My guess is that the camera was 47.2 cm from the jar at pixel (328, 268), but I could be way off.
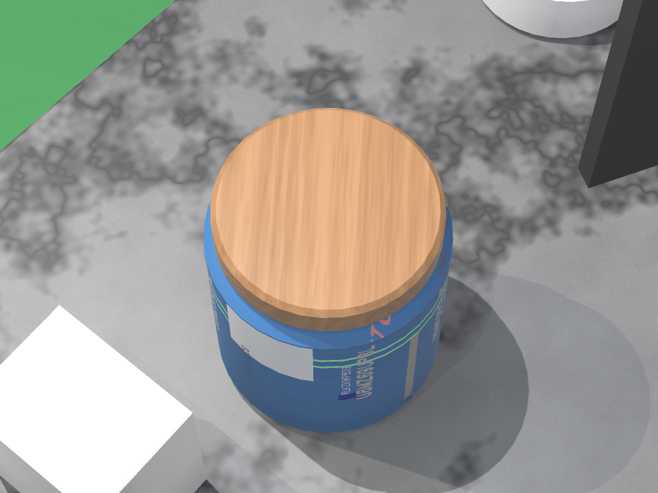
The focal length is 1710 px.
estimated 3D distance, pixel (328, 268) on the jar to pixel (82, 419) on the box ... 9.8 cm
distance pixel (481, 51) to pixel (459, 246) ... 9.2 cm
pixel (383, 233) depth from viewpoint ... 56.3 cm
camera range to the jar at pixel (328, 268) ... 55.8 cm
